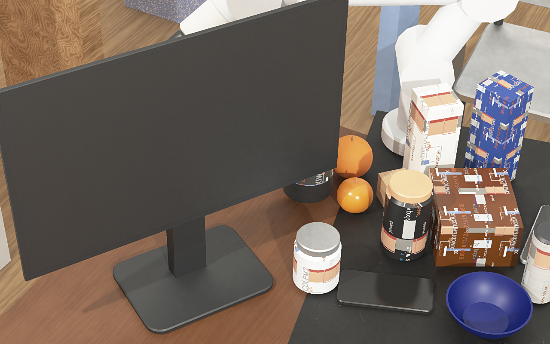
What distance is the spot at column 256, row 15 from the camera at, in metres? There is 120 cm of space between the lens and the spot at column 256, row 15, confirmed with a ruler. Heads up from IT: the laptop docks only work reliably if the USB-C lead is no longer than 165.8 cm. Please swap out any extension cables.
1.2 m.
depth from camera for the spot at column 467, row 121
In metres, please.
2.95 m.
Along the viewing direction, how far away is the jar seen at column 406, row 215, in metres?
1.37 m.
